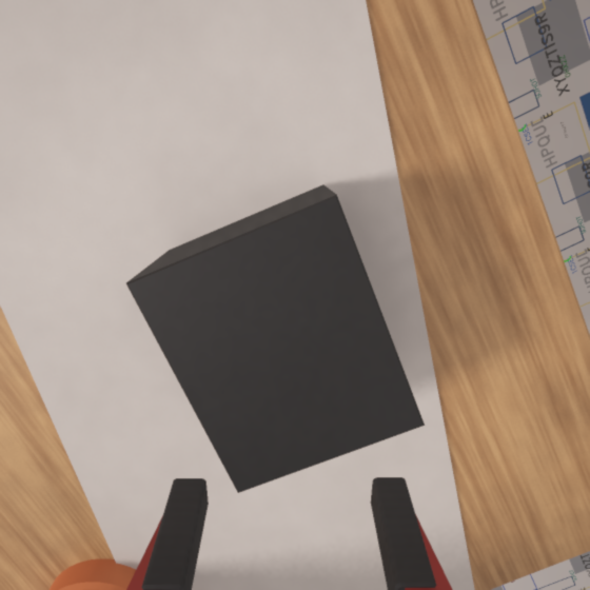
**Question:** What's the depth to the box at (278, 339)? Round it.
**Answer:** ~21 cm

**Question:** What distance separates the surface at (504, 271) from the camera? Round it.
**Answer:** ~29 cm

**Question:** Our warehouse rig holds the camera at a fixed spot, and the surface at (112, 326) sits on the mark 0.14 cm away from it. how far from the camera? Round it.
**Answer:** It looks closer to 29 cm, so I'd double-check that 0.14 cm.

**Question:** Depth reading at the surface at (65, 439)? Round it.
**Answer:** ~31 cm

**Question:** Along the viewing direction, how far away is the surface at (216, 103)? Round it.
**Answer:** ~26 cm

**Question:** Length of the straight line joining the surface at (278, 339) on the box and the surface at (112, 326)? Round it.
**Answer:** ~13 cm

